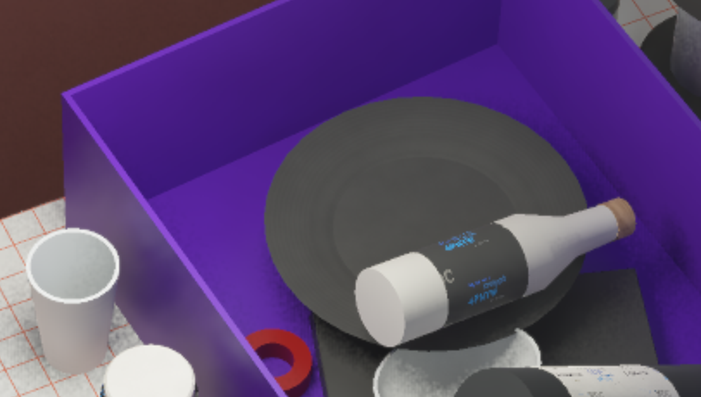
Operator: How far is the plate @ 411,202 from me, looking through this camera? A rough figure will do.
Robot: That's 302 cm.
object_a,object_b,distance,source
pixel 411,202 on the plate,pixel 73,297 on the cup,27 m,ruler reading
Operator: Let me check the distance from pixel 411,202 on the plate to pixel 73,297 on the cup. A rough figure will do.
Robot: That 27 m doesn't fit this picture. I'd estimate 27 cm.
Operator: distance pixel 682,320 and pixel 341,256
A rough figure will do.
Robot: 27 cm or so.
